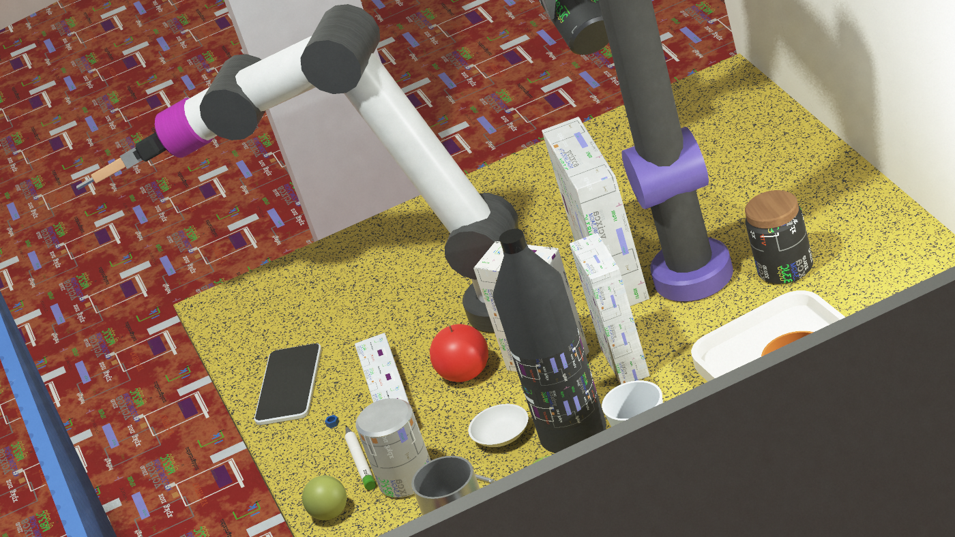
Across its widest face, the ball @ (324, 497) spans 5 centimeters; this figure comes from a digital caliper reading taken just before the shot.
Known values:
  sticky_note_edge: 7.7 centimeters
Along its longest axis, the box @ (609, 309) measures 18 centimeters.
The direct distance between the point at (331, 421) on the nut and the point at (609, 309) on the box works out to 38 centimeters.
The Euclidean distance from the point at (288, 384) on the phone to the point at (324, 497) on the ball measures 29 centimeters.
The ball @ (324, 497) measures 5 centimeters across.
